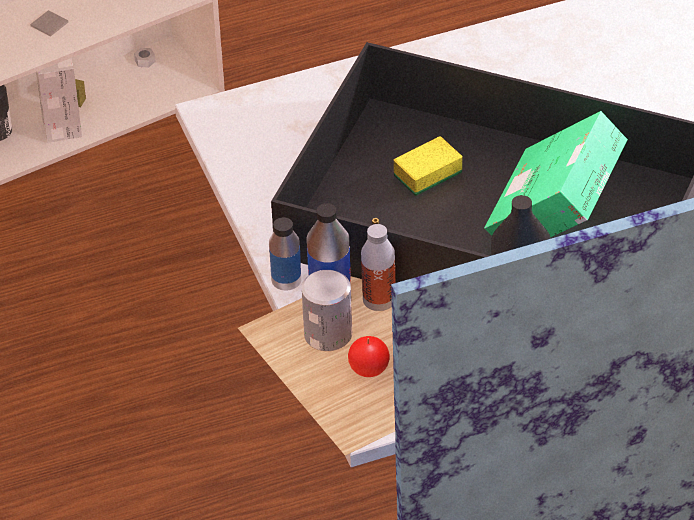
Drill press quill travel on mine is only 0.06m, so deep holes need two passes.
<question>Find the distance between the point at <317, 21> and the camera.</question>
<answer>6.44m.</answer>
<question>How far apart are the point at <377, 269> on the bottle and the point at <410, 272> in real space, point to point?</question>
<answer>0.08m</answer>
